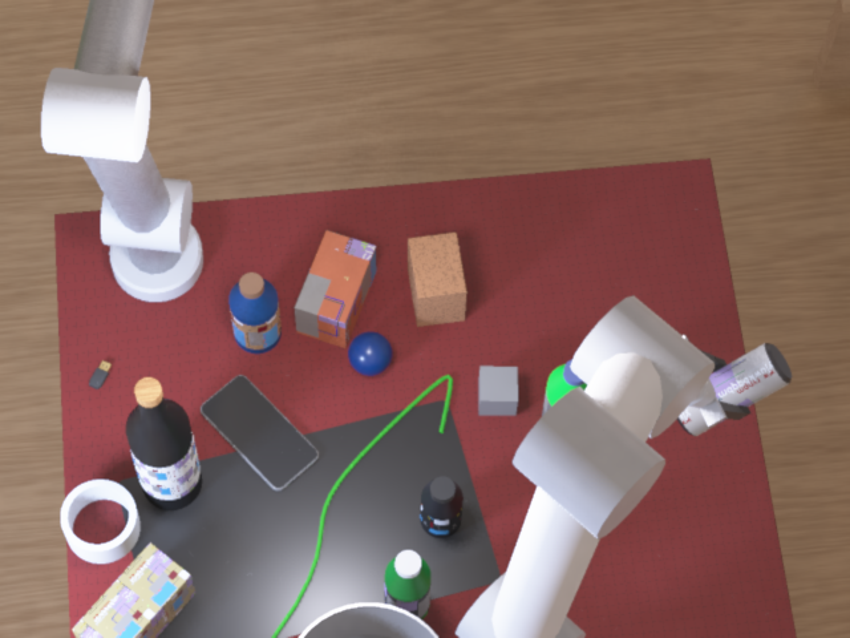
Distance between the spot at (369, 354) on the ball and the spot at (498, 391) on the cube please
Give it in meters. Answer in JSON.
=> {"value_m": 0.17}
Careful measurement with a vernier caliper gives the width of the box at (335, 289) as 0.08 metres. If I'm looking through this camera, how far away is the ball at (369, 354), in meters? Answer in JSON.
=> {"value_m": 2.73}
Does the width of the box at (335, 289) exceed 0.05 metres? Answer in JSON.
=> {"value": true}
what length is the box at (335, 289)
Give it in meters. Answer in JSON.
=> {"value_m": 0.14}
